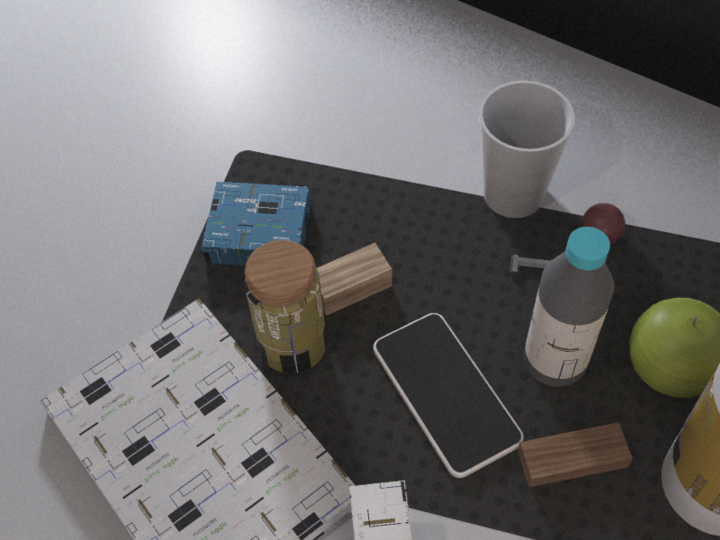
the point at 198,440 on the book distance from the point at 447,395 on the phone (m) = 0.211
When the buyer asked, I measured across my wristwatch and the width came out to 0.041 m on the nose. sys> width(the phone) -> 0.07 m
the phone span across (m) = 0.07
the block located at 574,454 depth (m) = 0.791
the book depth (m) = 0.801
